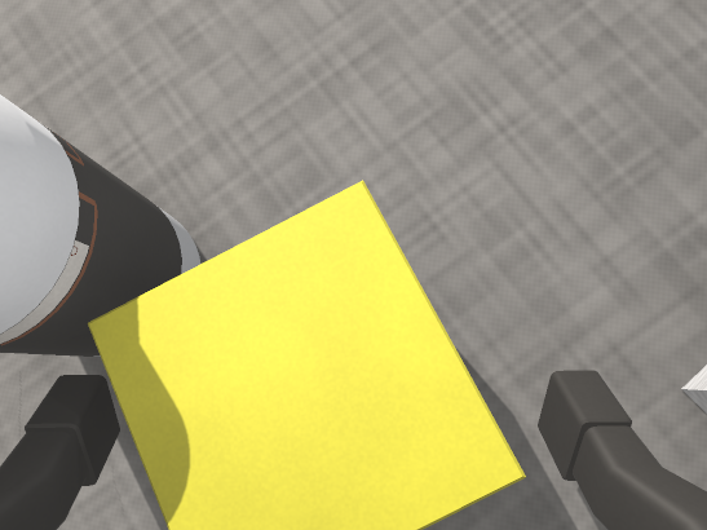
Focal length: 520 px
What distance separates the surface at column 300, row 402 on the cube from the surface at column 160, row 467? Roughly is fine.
3 centimetres
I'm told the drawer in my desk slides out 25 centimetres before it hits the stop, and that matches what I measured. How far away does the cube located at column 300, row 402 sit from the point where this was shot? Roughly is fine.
9 centimetres
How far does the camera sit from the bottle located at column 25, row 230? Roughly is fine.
8 centimetres
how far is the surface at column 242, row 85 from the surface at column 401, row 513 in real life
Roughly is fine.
13 centimetres
